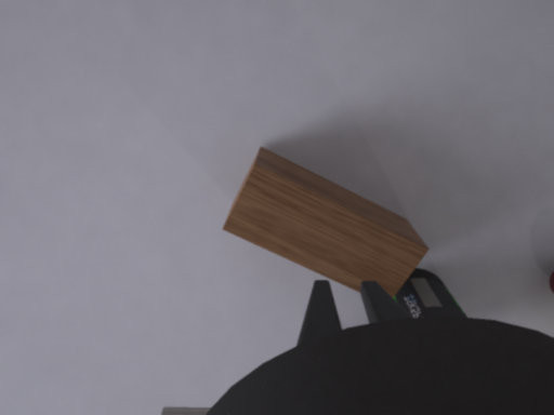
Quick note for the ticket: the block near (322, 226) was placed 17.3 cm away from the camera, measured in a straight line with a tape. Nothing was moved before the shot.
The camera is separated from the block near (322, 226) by 17.3 cm.
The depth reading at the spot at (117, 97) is 19 cm.
